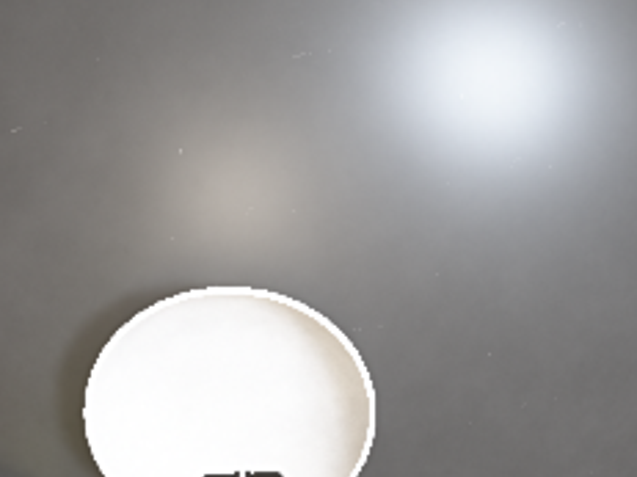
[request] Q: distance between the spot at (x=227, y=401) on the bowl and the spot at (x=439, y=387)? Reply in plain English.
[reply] The spot at (x=227, y=401) on the bowl and the spot at (x=439, y=387) are 12.8 cm apart.
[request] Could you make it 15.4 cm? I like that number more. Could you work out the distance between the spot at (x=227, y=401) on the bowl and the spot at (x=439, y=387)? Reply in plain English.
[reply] Straight-line distance, the spot at (x=227, y=401) on the bowl to the spot at (x=439, y=387): 12.8 cm.
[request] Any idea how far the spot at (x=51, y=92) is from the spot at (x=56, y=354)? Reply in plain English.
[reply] A string stretched from the spot at (x=51, y=92) to the spot at (x=56, y=354) would measure 14.8 cm.
